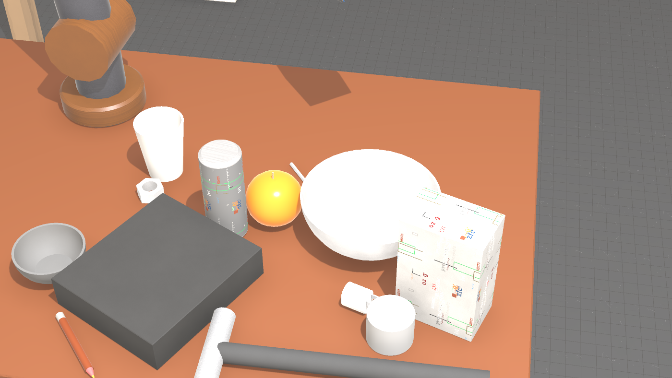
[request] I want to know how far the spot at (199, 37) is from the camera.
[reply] 2.914 metres
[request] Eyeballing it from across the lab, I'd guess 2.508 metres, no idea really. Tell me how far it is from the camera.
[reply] 2.914 metres
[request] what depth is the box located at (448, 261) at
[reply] 1.103 metres
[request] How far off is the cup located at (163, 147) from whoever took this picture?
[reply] 1.329 metres
